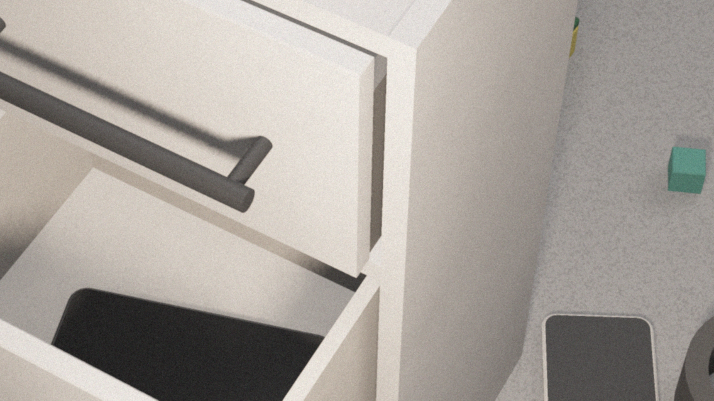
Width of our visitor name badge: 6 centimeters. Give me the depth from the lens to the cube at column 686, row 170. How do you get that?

Physical span ≈ 2.5 cm
Opposite edges: (668, 168), (705, 172)
Apparent span = √((705 − 668)² + (172 − 168)²) = 37 px
Focal length ≈ 1760 px
Distance = focal length × physical span ÷ apparent span = 1760 × 2.5 ÷ 37 = 118.9 cm
